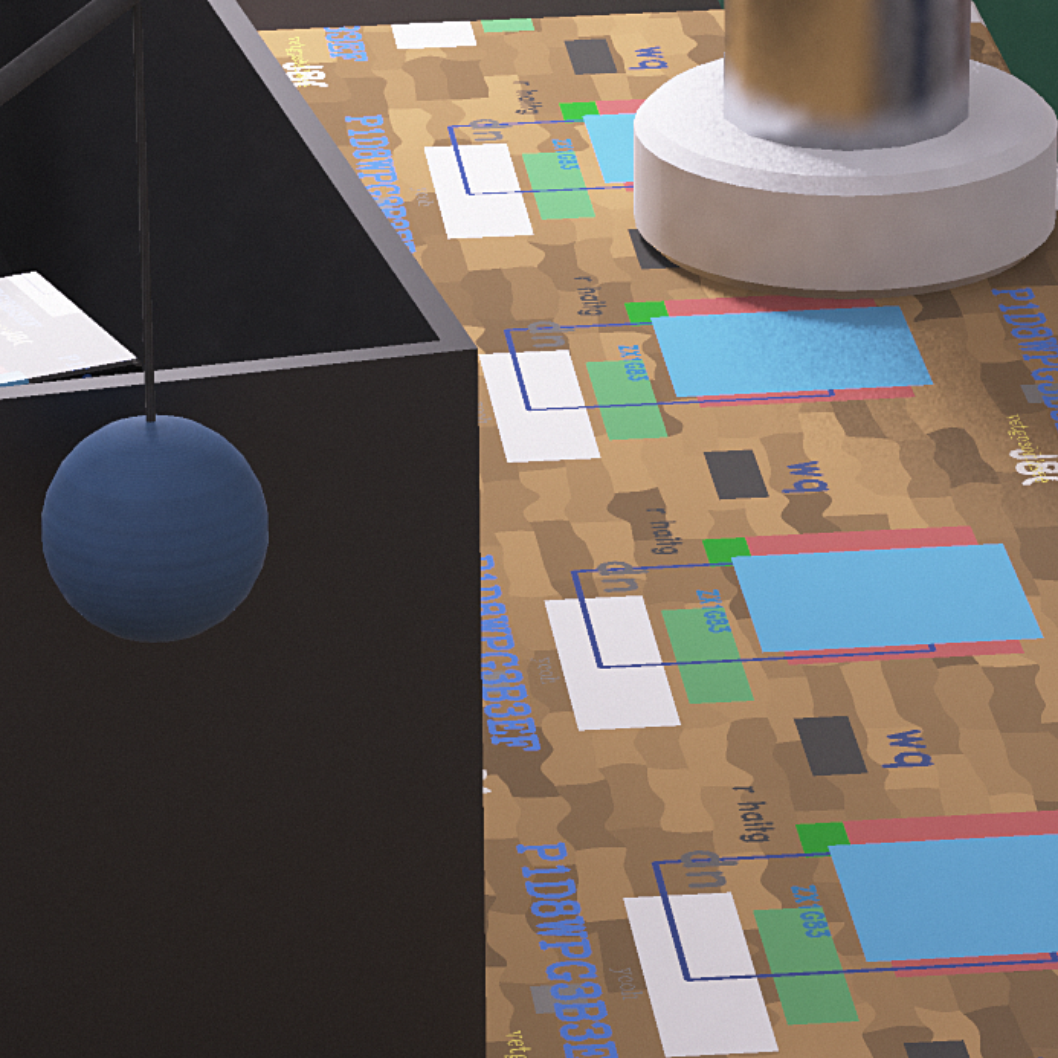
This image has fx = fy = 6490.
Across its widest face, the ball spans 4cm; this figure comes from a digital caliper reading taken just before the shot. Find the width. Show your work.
True span = 4.0 cm, as given
There's nothing to calculate: the width is 4.0 cm.
